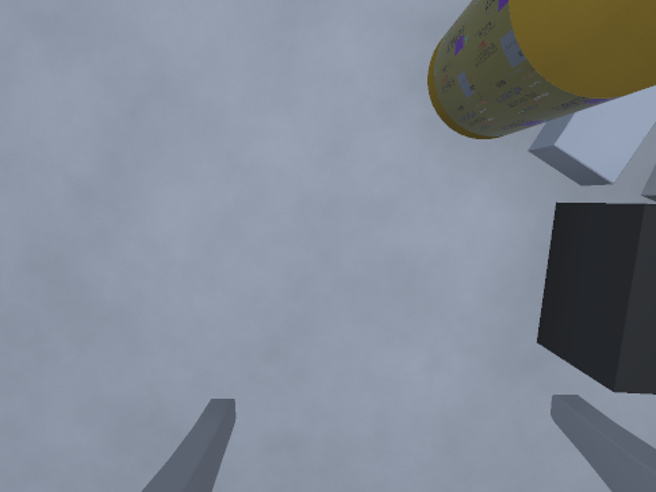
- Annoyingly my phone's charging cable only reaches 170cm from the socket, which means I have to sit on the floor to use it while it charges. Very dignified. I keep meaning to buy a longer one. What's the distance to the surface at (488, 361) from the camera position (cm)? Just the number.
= 29.7
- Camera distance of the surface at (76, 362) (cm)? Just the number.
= 28.9
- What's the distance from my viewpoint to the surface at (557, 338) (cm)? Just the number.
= 27.1
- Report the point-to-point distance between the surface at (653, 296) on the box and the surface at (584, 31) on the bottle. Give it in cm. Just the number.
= 13.5
